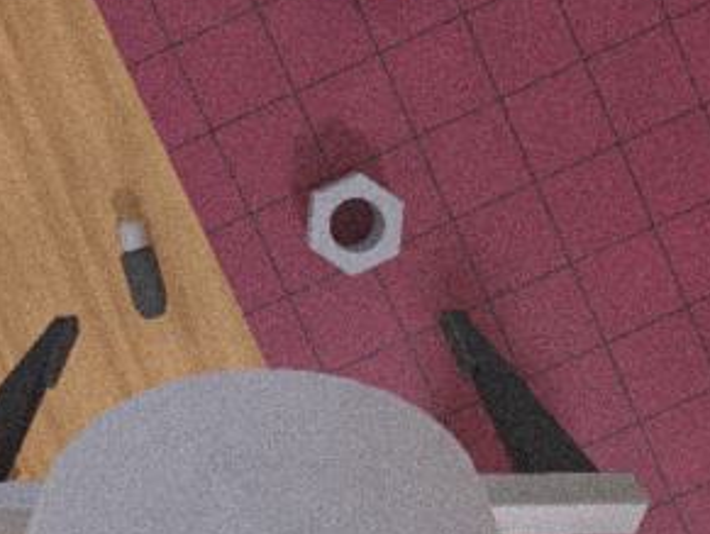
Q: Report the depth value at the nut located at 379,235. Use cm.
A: 24.8 cm.
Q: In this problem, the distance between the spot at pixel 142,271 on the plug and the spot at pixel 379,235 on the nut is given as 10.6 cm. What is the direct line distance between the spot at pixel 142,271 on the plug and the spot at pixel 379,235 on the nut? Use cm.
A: 10.6 cm.
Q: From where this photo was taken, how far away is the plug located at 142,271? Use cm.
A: 23.1 cm.
